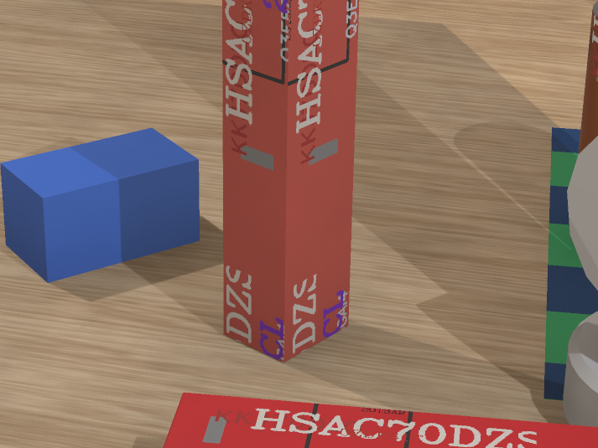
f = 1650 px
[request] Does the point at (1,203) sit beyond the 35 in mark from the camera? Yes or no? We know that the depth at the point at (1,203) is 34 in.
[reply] No.
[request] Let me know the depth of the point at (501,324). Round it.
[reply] Roughly 30 in.
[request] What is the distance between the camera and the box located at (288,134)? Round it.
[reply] Roughly 27 in.
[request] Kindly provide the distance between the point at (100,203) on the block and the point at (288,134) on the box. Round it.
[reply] Roughly 6 in.
